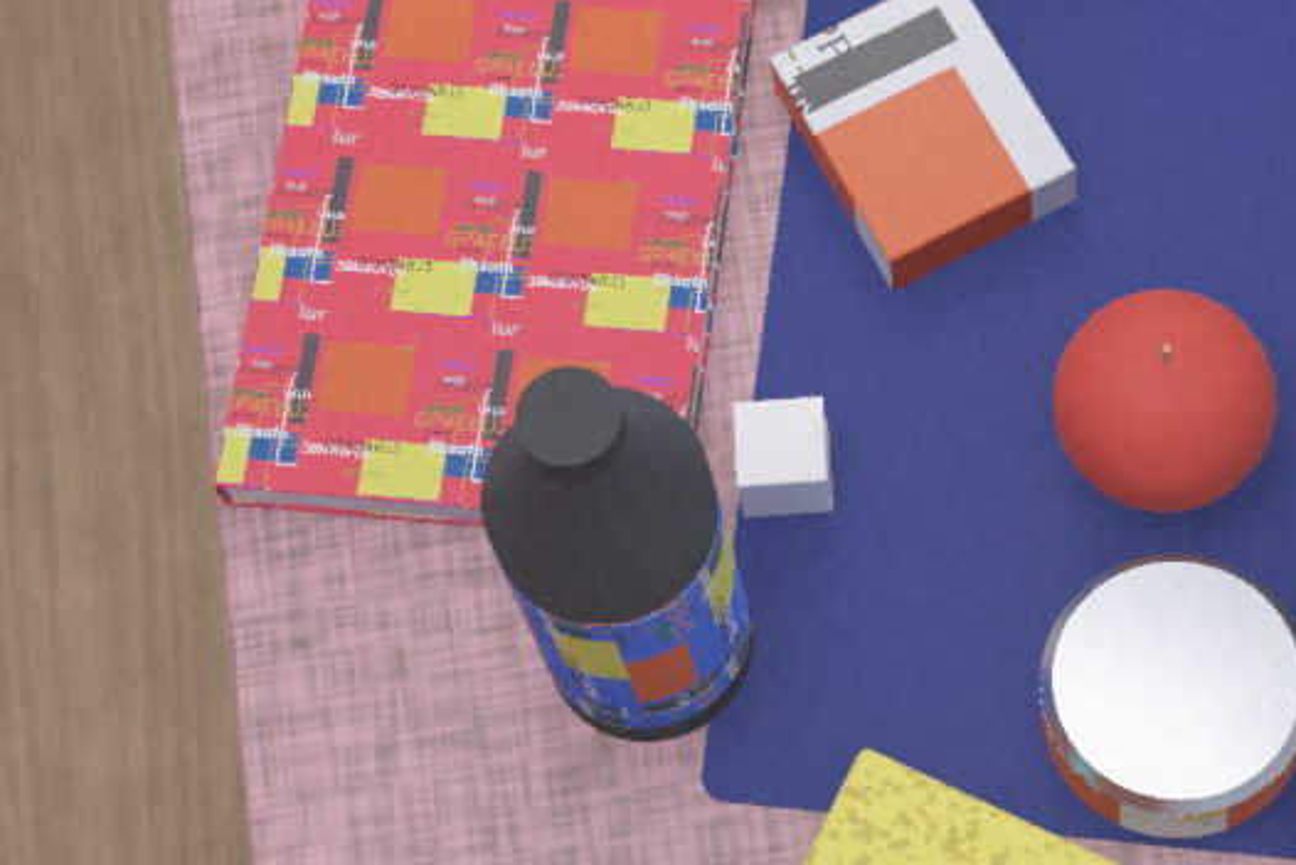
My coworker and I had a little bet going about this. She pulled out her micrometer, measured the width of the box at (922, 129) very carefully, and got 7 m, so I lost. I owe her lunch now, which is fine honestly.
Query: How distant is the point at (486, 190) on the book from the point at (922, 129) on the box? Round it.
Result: Approximately 15 centimetres
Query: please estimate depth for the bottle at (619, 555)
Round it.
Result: Approximately 100 centimetres
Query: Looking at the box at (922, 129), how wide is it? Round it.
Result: That 7 m doesn't fit this picture. I'd estimate 7 centimetres.
